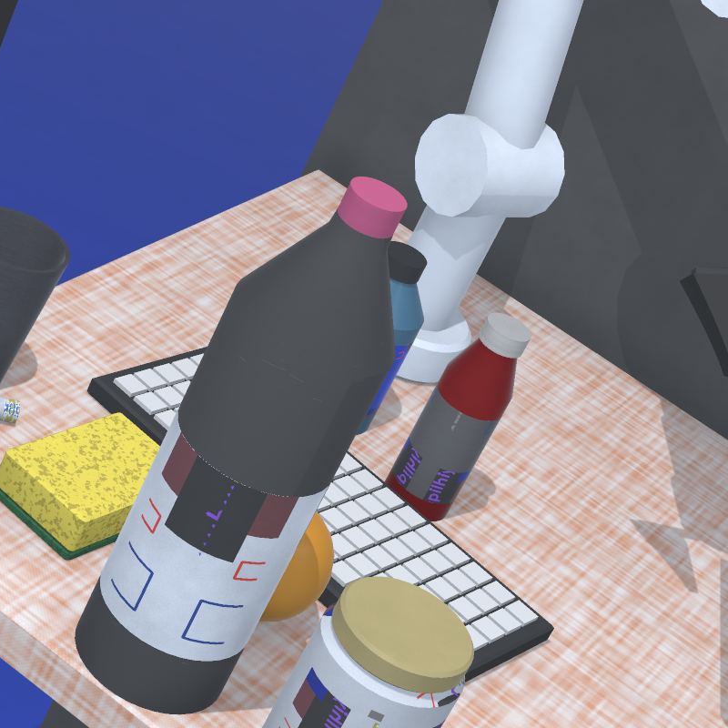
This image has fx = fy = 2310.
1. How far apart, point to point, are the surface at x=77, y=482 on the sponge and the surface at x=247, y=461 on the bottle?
199 mm.
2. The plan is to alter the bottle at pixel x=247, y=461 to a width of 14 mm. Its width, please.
86 mm.
